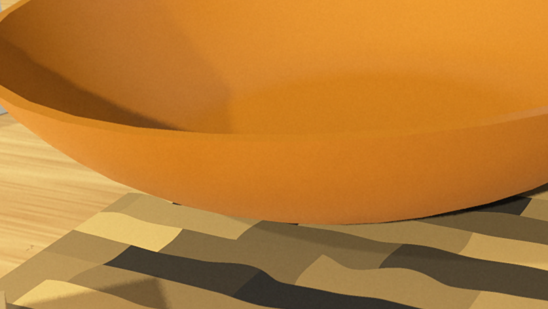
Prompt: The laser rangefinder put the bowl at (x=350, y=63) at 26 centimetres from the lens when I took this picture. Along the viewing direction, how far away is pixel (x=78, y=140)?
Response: ~16.3 centimetres

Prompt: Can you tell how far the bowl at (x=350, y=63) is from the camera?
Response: 26 centimetres

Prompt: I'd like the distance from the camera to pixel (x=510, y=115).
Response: ~14.7 centimetres

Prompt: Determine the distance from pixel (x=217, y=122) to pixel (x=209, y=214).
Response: ~3.8 centimetres

